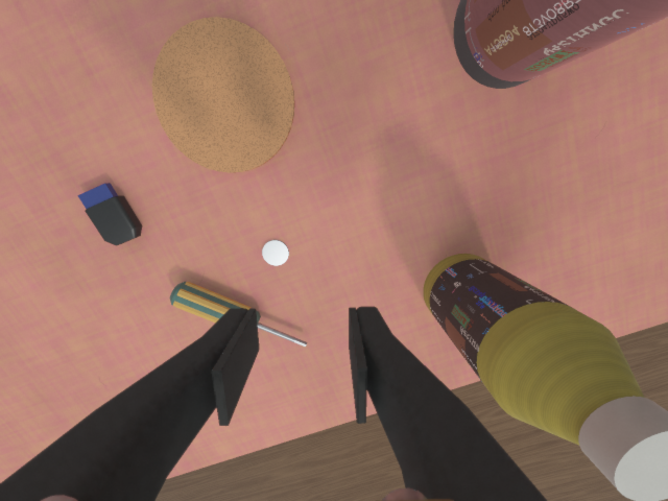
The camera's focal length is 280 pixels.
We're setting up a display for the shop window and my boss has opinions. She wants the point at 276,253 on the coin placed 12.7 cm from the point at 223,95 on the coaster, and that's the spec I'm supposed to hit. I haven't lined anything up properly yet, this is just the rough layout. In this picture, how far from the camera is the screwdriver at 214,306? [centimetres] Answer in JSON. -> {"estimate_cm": 20.1}
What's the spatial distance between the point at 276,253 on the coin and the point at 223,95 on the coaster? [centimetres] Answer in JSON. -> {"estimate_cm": 10.9}
